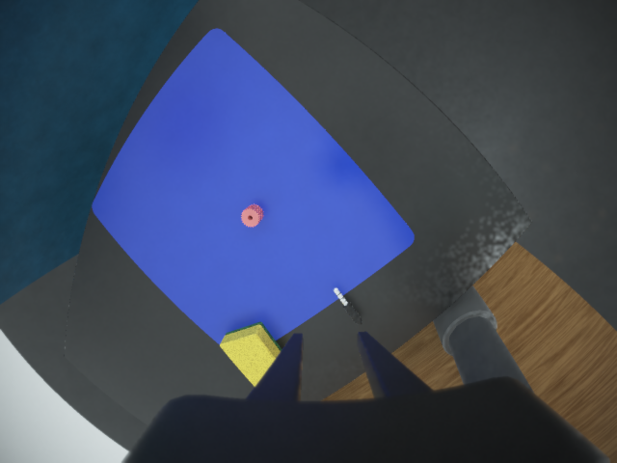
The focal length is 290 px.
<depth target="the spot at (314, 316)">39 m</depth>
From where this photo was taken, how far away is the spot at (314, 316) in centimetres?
I think there's been a mix-up: it looks like 39.4 centimetres, not 39 m.

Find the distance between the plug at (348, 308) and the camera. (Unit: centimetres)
The depth is 36.8 centimetres.

